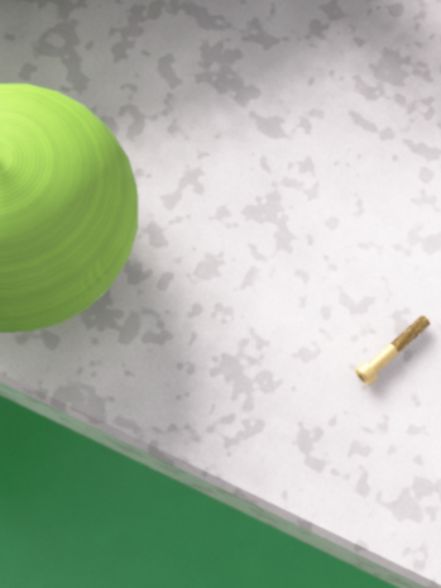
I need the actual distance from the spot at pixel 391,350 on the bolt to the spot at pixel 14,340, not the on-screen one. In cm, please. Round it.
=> Looks like 11 cm.
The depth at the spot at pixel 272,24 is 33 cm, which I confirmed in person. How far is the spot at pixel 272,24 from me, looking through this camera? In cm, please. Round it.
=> The camera is 33 cm from the spot at pixel 272,24.
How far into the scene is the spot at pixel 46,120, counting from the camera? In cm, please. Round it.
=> 26 cm from the camera.
